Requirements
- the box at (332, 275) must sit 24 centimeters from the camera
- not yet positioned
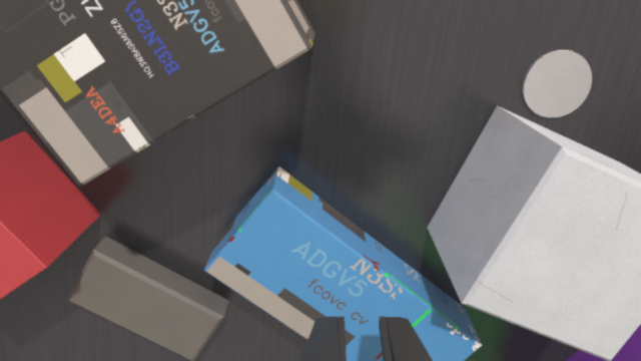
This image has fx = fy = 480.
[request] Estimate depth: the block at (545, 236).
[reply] The block at (545, 236) sits about 14.2 centimeters away.
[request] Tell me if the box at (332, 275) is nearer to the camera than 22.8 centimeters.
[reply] Yes.
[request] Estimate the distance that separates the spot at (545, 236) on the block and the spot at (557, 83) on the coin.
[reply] About 6.8 centimeters, straight-line.
